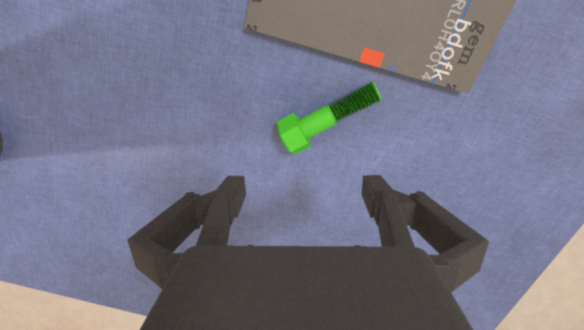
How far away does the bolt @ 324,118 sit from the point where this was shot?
24.5 centimetres
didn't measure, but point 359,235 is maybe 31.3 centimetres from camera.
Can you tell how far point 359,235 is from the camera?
31.9 centimetres
